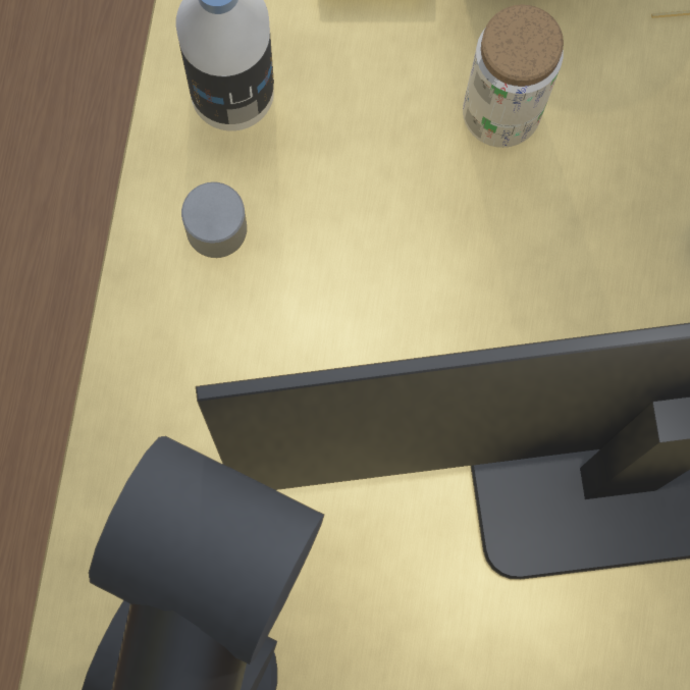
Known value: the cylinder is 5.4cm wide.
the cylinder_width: 5.4cm.
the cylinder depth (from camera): 134.7cm.
